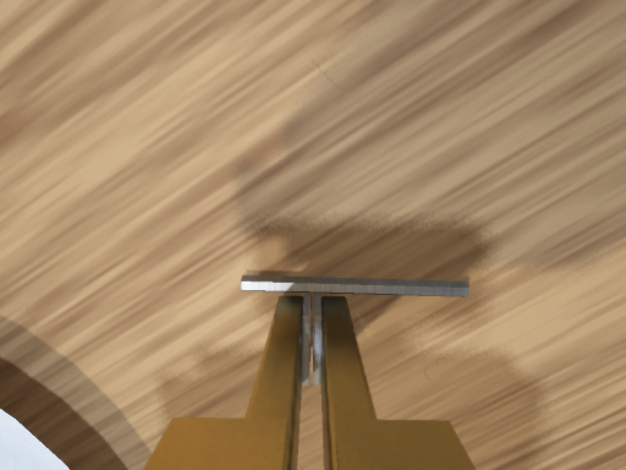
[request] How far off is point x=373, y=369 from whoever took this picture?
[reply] 0.12 m
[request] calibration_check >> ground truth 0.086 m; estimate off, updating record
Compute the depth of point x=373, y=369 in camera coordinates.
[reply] 0.086 m
